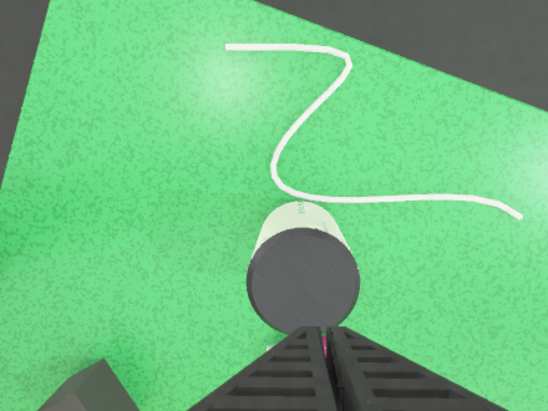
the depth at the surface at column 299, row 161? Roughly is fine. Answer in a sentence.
The depth at the surface at column 299, row 161 is 0.33 metres.

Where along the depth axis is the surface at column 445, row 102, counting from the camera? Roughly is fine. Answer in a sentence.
Along the camera's viewing axis, the surface at column 445, row 102 is 0.32 metres out.

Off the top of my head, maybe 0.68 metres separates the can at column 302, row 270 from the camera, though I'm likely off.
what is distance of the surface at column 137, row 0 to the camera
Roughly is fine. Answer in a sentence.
In camera coordinates, the surface at column 137, row 0 has a depth of 0.31 metres.

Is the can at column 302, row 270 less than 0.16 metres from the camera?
No

